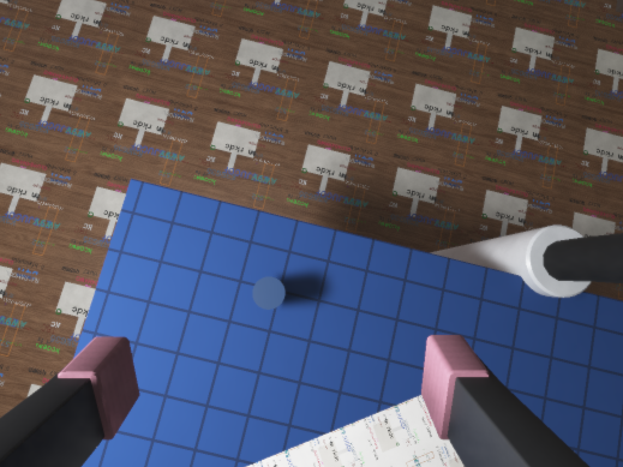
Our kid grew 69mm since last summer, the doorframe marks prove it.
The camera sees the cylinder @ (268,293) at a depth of 377mm.
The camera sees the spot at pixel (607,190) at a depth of 1247mm.
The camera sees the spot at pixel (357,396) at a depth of 420mm.
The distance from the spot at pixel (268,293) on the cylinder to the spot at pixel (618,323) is 447mm.
